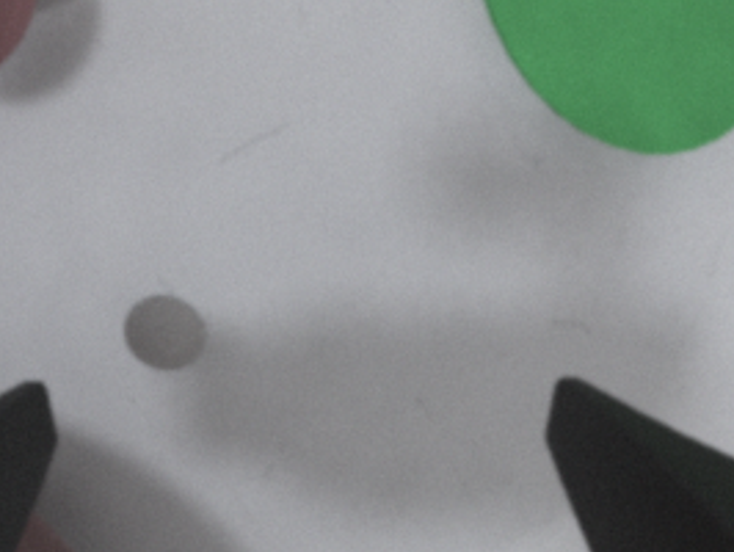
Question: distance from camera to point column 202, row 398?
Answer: 0.156 m.

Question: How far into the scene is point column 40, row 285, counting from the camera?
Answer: 0.138 m.

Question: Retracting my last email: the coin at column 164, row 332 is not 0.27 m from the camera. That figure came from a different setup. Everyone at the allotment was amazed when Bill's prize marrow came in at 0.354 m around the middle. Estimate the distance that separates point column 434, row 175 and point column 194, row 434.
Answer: 0.095 m.

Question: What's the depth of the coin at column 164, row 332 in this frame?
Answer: 0.145 m.

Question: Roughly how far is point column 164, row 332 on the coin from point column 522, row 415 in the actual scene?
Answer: 0.104 m.

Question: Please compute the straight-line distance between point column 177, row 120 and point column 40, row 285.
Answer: 0.056 m.

